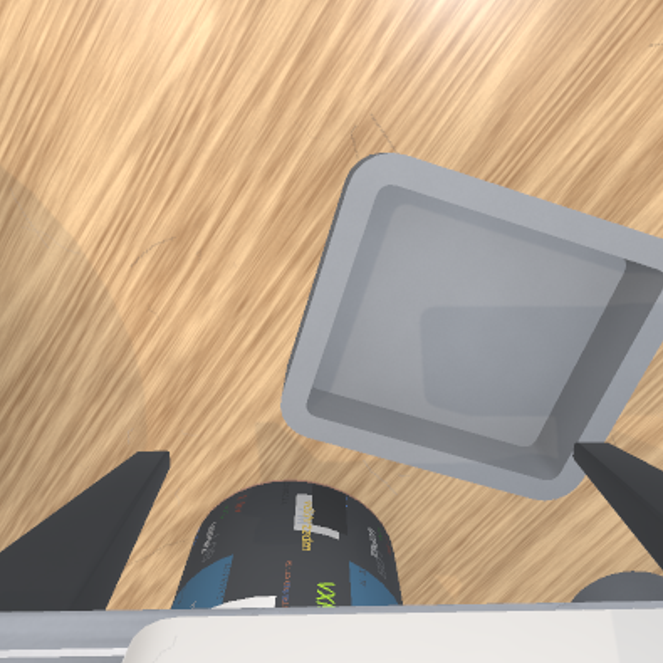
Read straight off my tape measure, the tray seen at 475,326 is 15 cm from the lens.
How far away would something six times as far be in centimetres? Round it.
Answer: 90 cm
